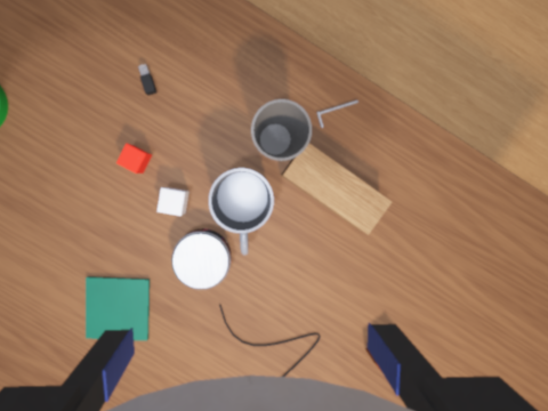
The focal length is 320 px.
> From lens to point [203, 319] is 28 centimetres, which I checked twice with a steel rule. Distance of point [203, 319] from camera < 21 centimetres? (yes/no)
No.
